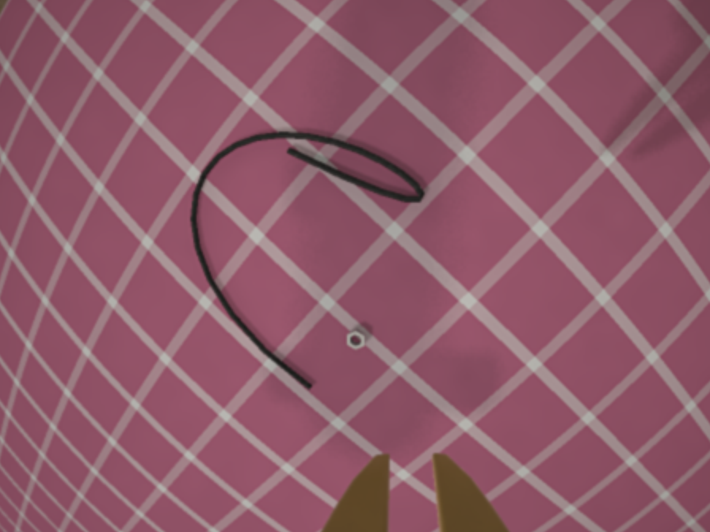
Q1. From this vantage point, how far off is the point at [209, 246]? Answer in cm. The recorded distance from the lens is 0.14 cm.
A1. I think there's been a mix-up: it looks like 25.1 cm, not 0.14 cm.

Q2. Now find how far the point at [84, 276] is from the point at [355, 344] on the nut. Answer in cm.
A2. About 20.1 cm.

